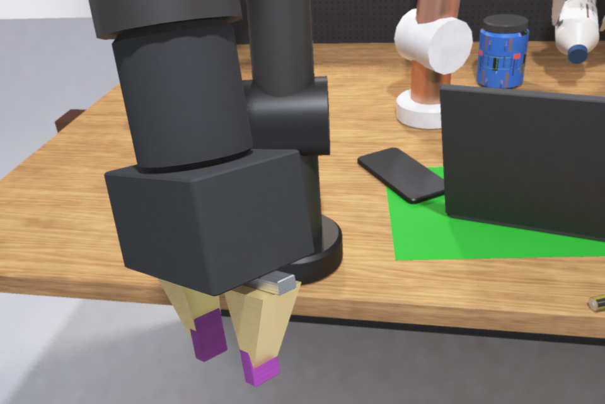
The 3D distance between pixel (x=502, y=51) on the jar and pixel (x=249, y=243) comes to 93.6 cm.
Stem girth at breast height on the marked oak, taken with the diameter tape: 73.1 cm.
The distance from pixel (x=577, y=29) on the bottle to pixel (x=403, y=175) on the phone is 43.9 cm.
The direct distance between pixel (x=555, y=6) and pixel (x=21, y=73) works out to 402.2 cm.
